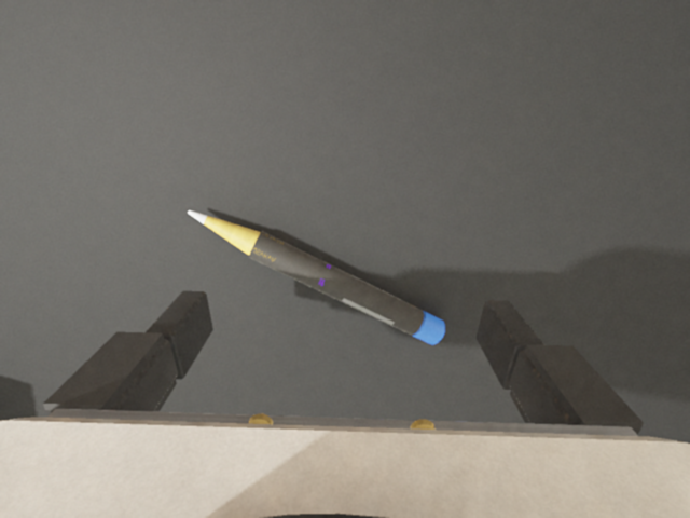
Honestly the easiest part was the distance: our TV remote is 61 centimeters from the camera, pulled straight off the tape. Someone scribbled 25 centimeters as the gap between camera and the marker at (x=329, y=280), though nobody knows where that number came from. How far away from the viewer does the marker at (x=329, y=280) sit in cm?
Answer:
14.9 centimeters
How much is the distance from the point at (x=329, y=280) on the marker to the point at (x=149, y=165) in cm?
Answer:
9.6 centimeters
